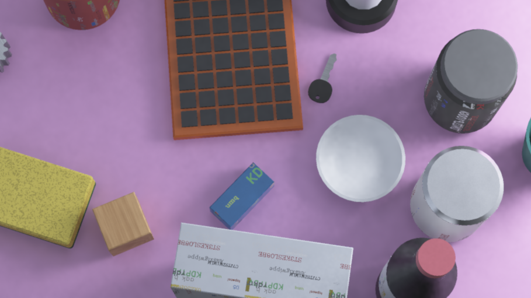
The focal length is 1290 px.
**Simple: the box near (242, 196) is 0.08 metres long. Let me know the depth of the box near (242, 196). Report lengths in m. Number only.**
1.58

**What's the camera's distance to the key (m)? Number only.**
1.64

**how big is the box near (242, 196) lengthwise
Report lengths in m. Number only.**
0.08

